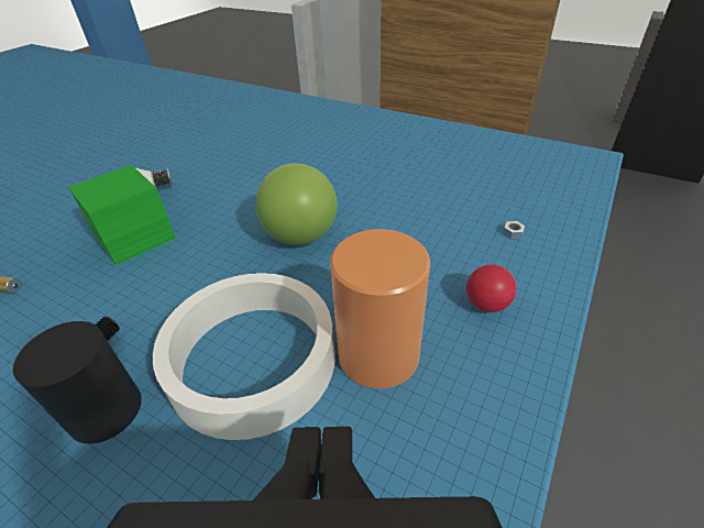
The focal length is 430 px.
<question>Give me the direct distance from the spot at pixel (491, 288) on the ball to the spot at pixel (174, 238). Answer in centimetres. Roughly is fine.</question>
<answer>23 centimeters</answer>
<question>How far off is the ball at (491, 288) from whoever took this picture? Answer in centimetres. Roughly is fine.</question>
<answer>24 centimeters</answer>
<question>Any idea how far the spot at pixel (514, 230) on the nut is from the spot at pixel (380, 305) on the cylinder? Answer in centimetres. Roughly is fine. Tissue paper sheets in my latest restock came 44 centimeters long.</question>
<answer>17 centimeters</answer>
